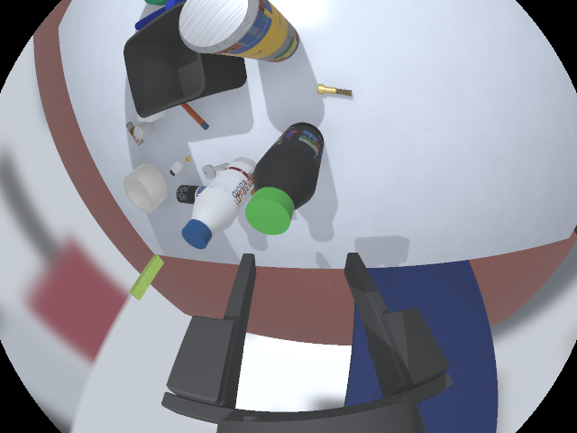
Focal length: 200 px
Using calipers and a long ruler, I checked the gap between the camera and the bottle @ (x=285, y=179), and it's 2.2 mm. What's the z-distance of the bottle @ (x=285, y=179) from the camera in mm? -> I think there's been a mix-up: it looks like 129 mm, not 2.2 mm.
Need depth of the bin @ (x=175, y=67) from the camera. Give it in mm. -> Maybe 180 mm.
